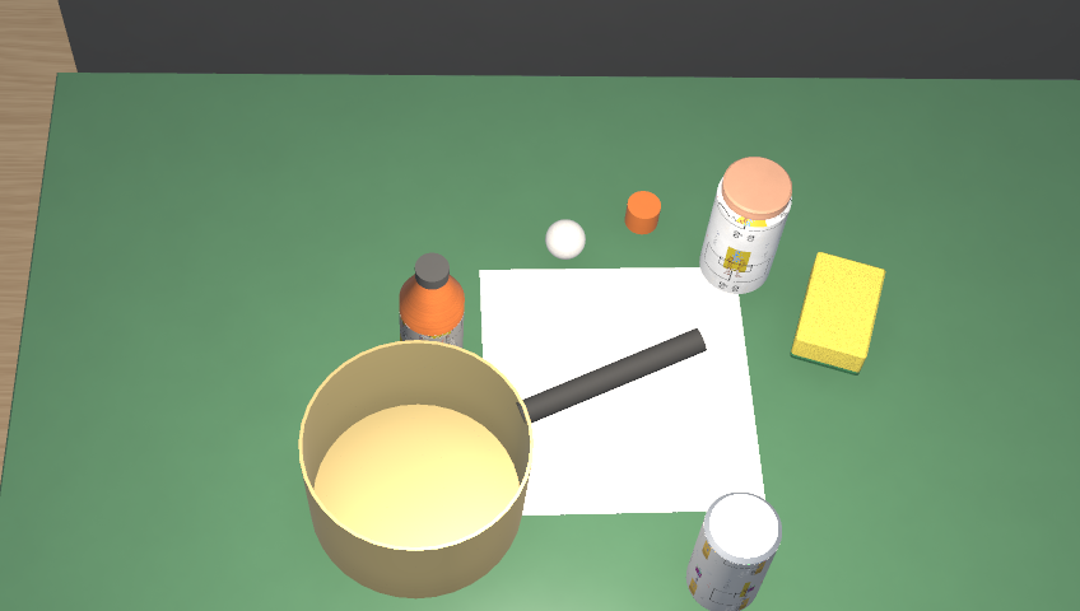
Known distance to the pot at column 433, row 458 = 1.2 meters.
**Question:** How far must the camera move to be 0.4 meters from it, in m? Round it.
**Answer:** That comes to 0.8 meters.

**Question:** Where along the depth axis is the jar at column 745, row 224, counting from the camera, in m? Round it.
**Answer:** The jar at column 745, row 224 sits 1.2 meters from the camera.

